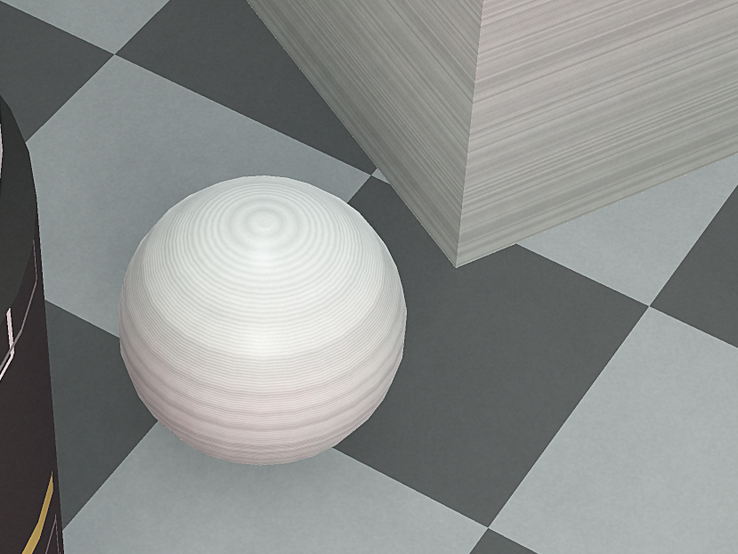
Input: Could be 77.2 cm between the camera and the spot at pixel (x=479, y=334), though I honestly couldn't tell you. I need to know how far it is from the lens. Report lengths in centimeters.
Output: 40.8
